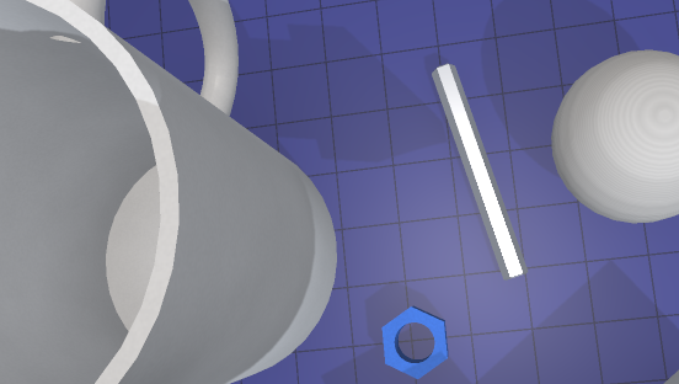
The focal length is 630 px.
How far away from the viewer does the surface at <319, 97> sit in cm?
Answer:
Approx. 21.9 centimeters
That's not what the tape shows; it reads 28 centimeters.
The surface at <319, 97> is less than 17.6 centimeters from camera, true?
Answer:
No
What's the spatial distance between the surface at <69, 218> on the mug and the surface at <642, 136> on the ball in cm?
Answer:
Approx. 21.2 centimeters
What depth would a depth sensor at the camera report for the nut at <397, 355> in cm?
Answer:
Approx. 24.3 centimeters
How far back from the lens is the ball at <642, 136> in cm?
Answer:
Approx. 19.2 centimeters
